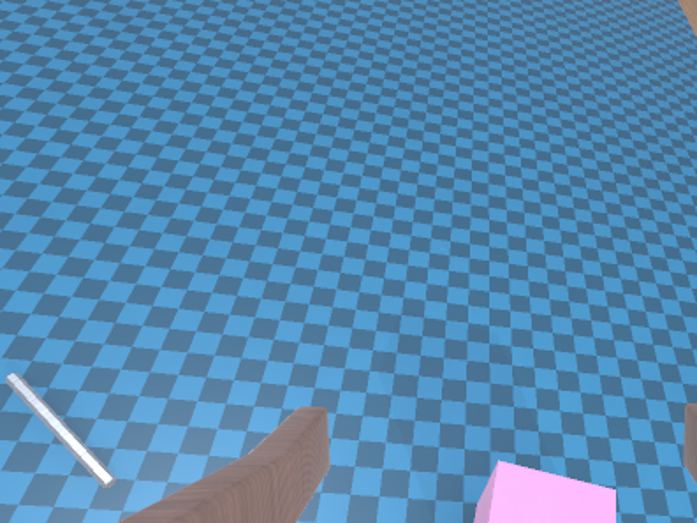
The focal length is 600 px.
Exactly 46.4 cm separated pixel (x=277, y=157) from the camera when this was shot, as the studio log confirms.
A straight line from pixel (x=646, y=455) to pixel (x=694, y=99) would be 43.1 cm long.
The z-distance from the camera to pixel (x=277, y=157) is 46.4 cm.
